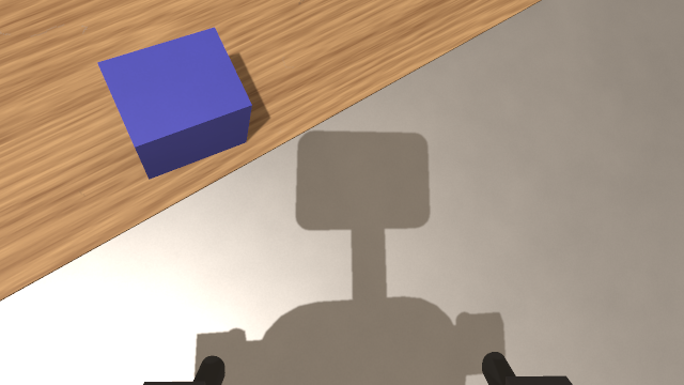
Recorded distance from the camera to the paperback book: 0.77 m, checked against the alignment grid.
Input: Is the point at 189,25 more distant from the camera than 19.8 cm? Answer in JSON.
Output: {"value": true}
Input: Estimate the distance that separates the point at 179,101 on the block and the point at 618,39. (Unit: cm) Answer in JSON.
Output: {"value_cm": 24.8}
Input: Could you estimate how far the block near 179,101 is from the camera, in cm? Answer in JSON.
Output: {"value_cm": 18.7}
